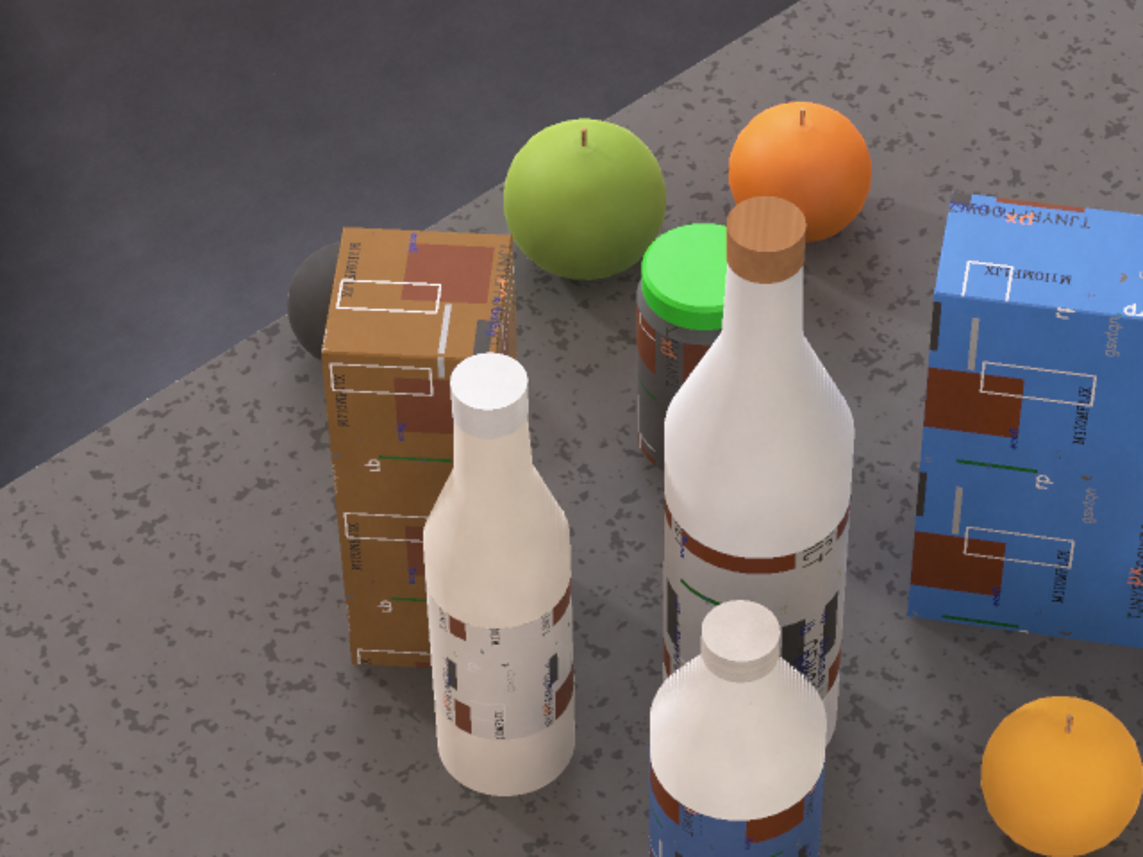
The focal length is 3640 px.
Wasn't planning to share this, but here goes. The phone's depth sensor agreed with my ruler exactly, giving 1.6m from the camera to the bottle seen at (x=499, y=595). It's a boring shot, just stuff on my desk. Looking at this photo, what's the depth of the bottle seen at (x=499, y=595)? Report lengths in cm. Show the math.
Depth ≈ 160.0 cm (from the question)
There's nothing to calculate: the depth is 160.0 cm.
